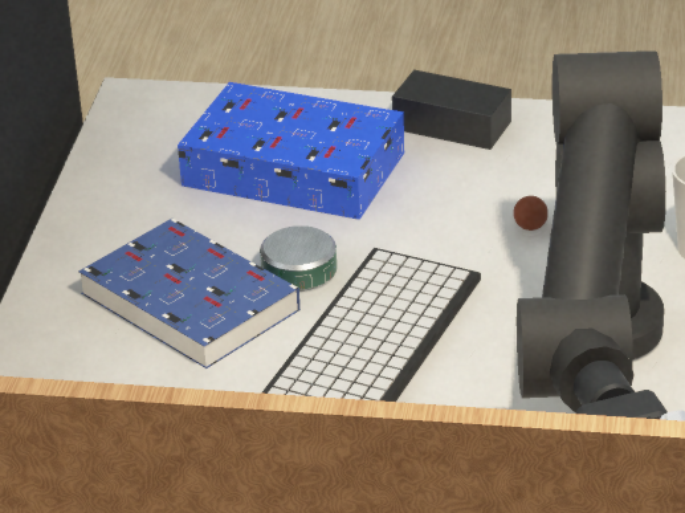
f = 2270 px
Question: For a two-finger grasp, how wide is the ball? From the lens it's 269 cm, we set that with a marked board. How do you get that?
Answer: Distance from the camera ≈ 269.0 cm, as given
Edge pixels: (518, 224), (543, 200)
Size in the image = √((543 − 518)² + (224 − 200)²) = 35 px
Physical size = distance from the camera × size in the image / focal length = 269.0 × 35 / 2270 = 4.1 cm
